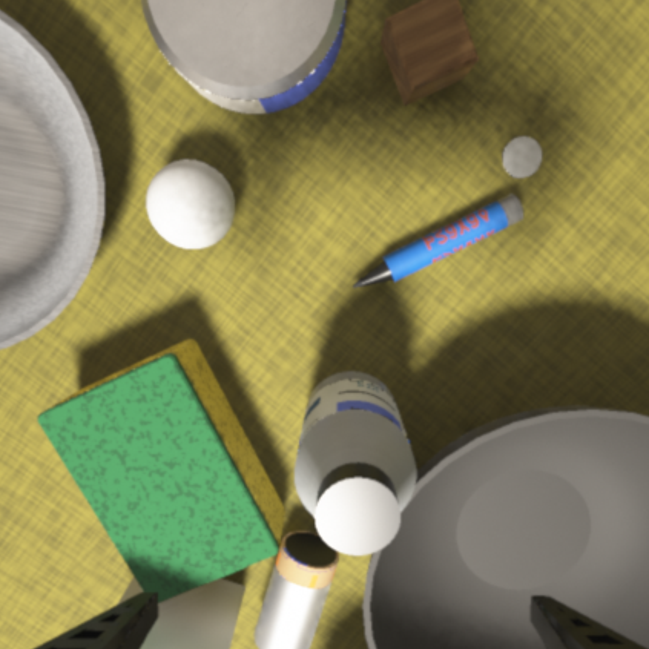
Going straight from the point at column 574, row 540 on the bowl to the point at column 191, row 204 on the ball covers 0.27 m.
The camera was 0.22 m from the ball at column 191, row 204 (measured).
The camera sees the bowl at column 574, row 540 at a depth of 0.28 m.
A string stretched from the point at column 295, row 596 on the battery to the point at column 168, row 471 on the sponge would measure 0.09 m.
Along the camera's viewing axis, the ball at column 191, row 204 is 0.22 m out.
